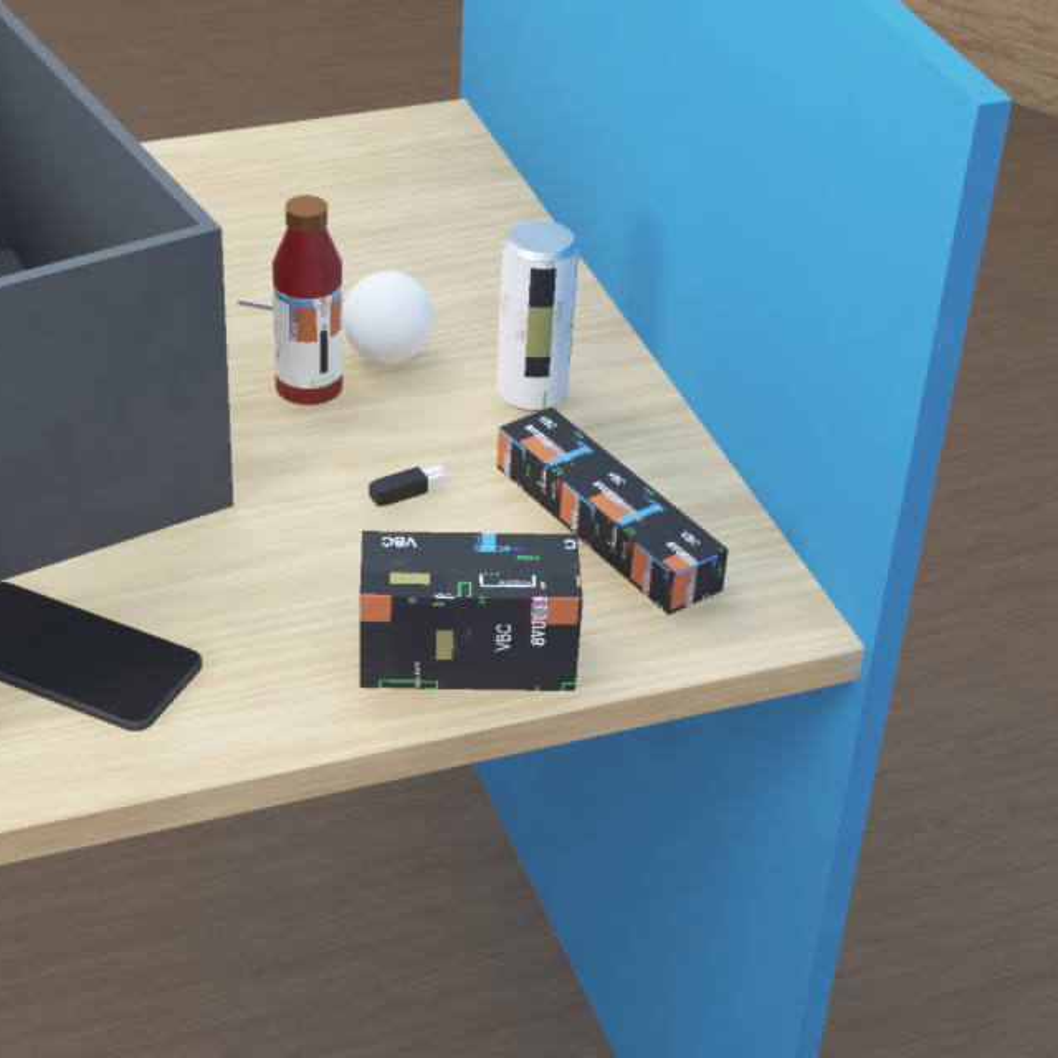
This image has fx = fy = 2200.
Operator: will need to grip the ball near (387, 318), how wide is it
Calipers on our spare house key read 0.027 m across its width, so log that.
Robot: 0.07 m
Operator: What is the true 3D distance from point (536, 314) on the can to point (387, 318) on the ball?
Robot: 0.12 m
